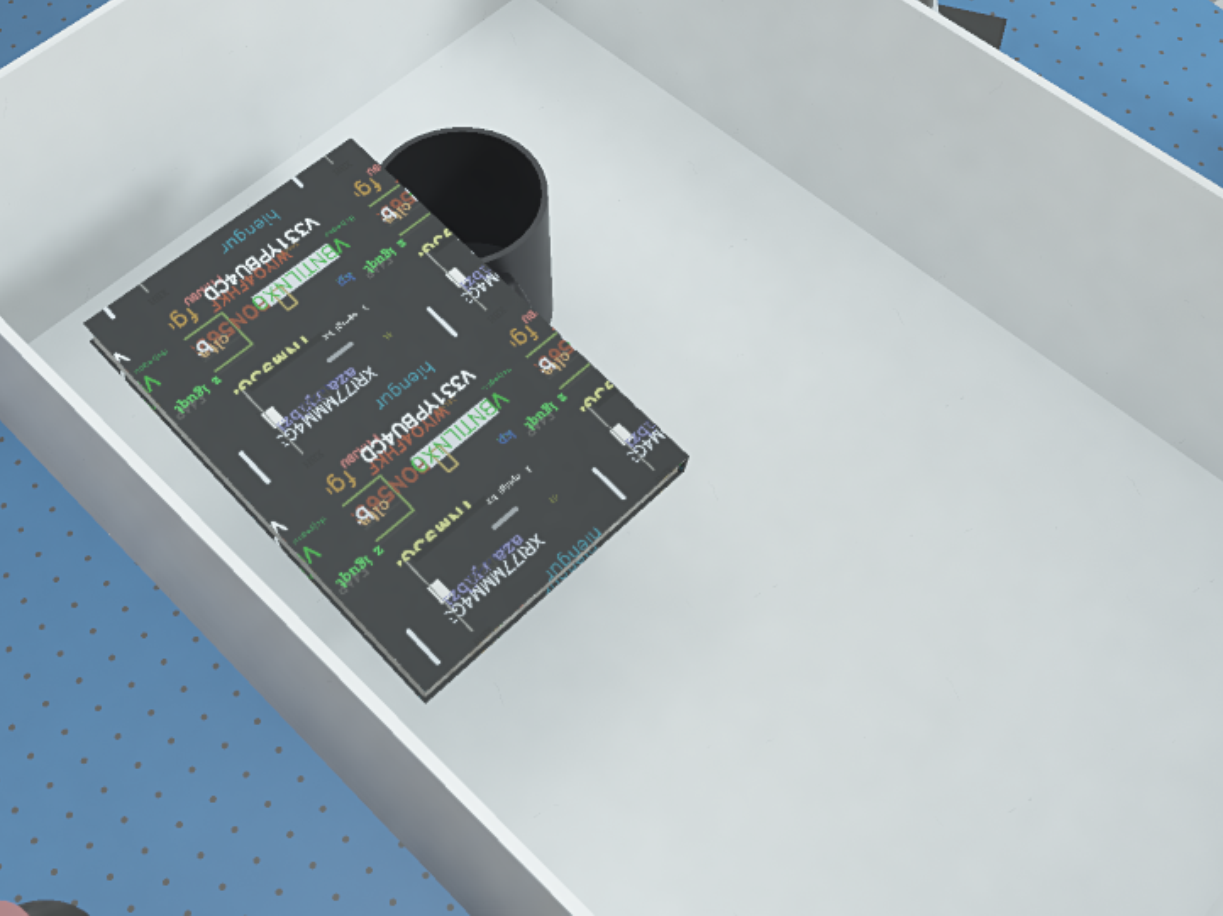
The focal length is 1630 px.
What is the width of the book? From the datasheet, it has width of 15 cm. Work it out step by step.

Physical size = 15.0 cm (as stated)
There's nothing to calculate: the width is 15.0 cm.
